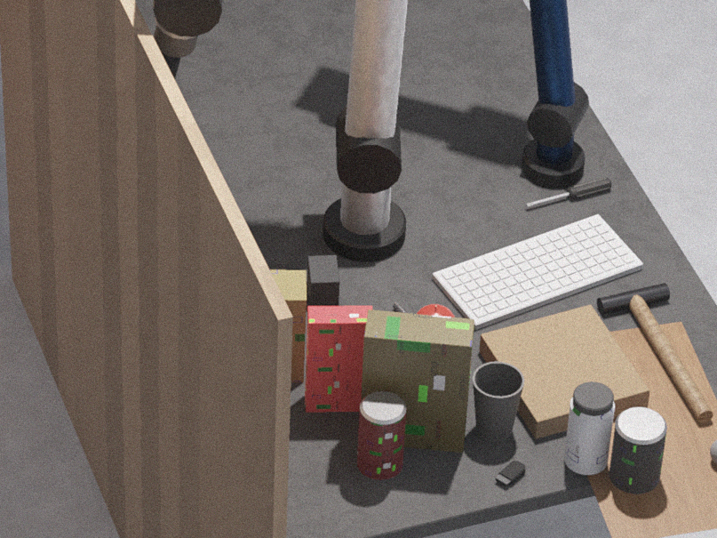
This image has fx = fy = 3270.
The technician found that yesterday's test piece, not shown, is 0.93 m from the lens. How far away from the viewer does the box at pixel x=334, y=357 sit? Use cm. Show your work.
Physical span: about 8.2 cm
Edge pixels: (306, 358), (362, 360)
Span in pixels = sqrt((362 - 306)^2 + (360 - 358)^2) = 56 px
Depth = focal length * physical span / span in pixels = 3270 * 8.2 / 56 = 478.8 cm
